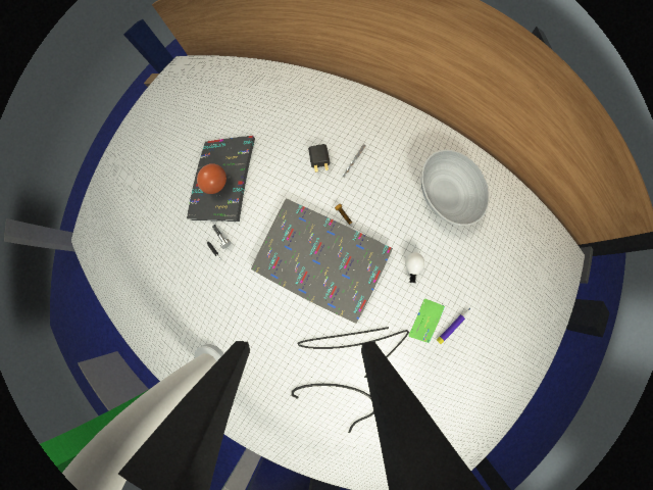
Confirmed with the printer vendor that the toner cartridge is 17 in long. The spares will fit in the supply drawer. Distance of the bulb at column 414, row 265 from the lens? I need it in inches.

14.9 in

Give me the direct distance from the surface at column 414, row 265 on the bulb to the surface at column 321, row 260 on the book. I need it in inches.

6.8 in

